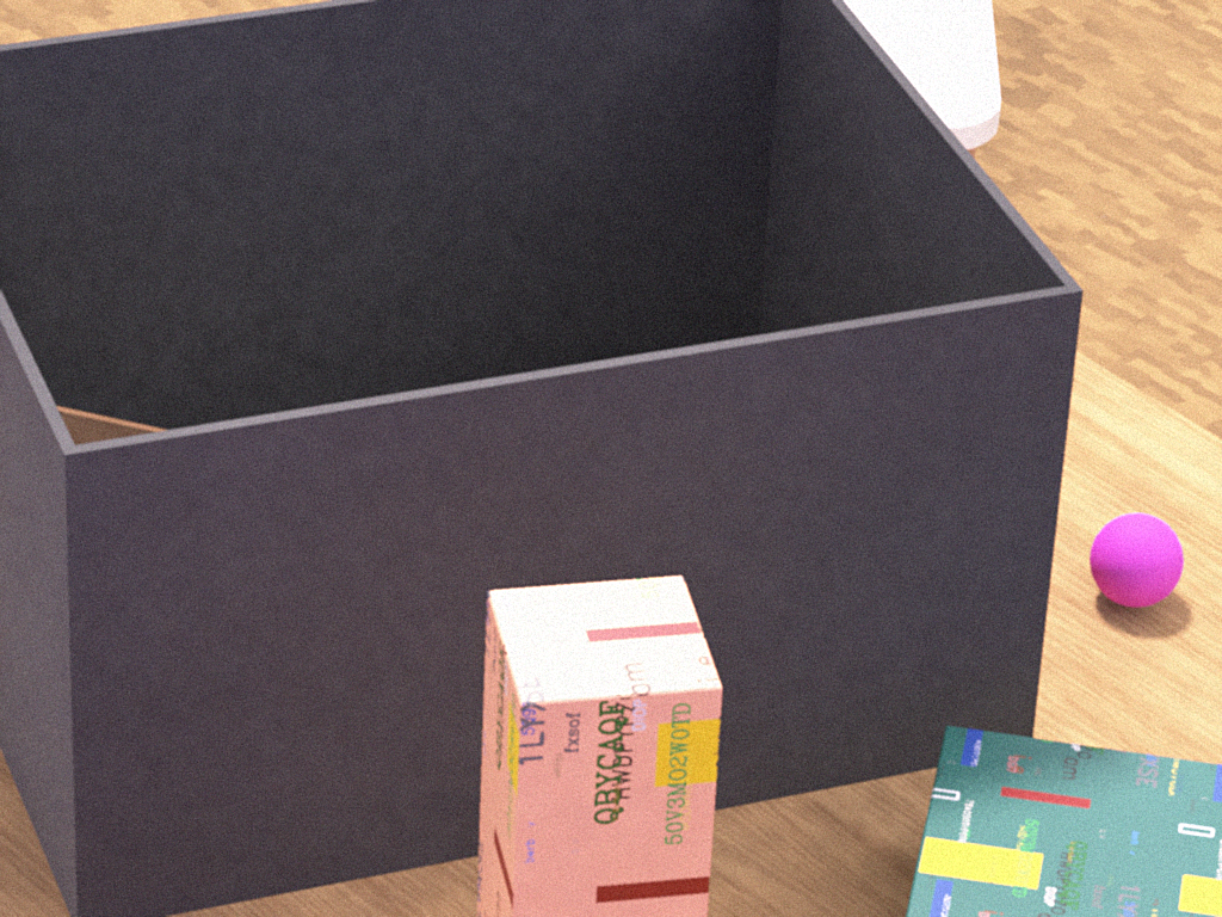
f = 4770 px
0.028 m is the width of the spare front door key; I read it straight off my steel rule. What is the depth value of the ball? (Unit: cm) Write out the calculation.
Real size ≈ 3.9 cm
Edge pixels: (1090, 560), (1183, 560)
Size in the image = 1183 - 1090 = 93 px
Depth = focal length * real size / size in the image = 4770 * 3.9 / 93 = 200.0 cm
